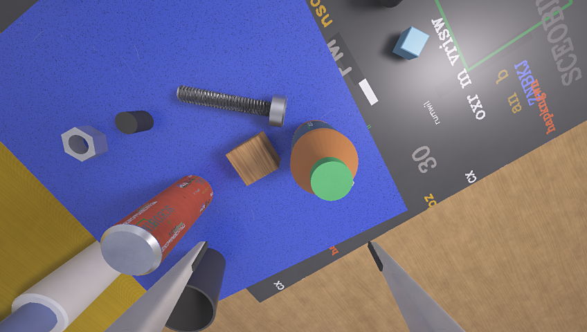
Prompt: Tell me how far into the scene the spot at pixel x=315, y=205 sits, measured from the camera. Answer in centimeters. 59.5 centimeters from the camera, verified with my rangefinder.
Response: 59.5 centimeters

